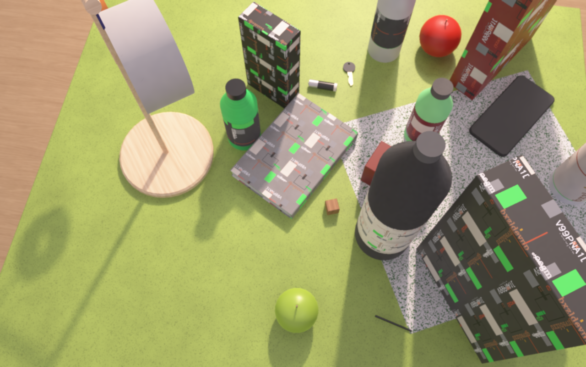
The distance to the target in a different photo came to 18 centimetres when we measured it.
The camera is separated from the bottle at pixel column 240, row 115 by 77 centimetres.
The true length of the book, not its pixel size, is 19 centimetres.
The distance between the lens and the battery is 91 centimetres.
